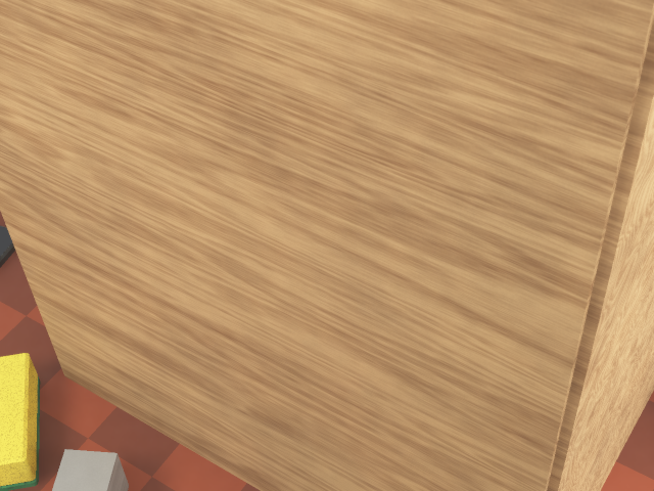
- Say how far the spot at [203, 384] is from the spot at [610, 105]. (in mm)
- About 360 mm.
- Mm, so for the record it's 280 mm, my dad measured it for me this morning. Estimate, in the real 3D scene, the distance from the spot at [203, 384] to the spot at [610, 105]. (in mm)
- 280 mm.
